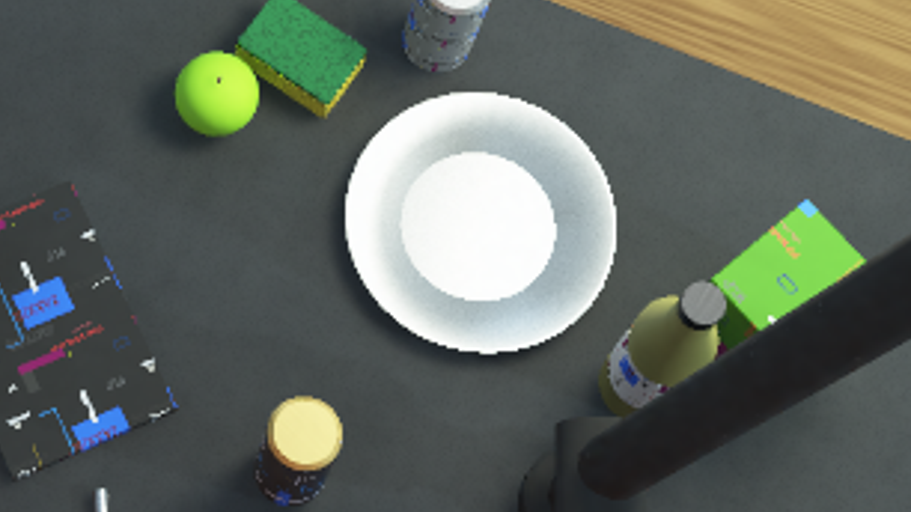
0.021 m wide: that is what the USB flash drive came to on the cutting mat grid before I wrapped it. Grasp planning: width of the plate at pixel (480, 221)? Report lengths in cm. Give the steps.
Depth ~ 230.3 cm
Endpoints: (346, 221), (614, 221)
Size in pixels = 614 - 346 = 268 px
Focal length ~ 3030 px
Real size = depth * size in pixels / focal length = 230.3 * 268 / 3030 = 20.4 cm
